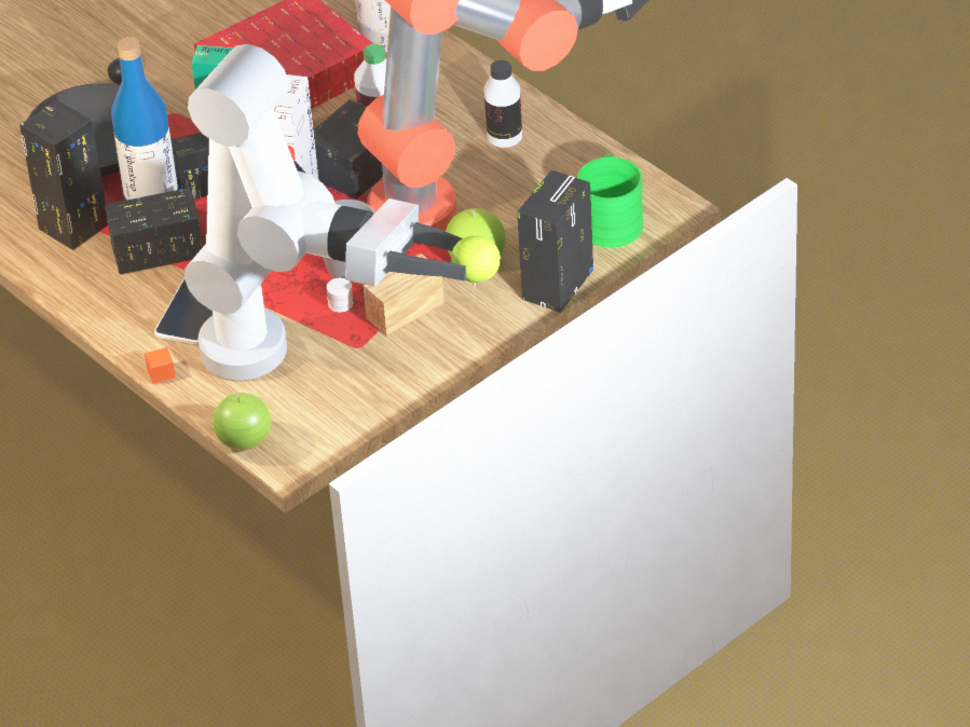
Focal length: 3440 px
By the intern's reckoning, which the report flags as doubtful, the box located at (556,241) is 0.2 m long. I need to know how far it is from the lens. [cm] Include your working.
Actual span ≈ 19.2 cm
Edge pixels: (552, 170), (557, 311)
Span in pixels = sqrt((557 - 552)^2 + (311 - 170)^2) = 141 px
Distance = focal length * actual span / span in pixels = 3440 * 19.2 / 141 = 468.4 cm
